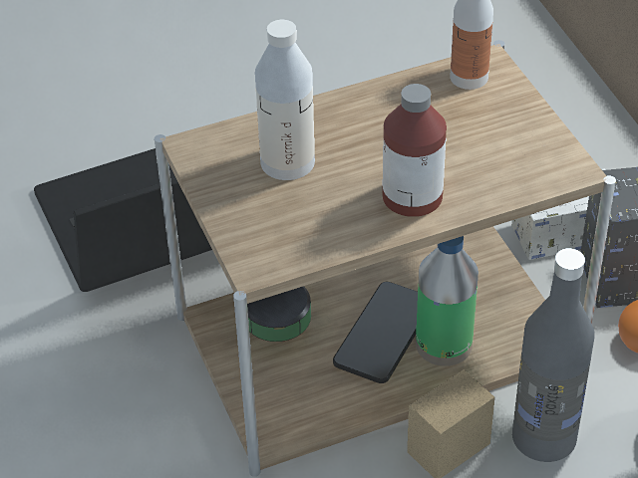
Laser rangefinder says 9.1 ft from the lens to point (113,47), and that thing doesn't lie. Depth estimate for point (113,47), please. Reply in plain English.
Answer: That's 9.1 ft.
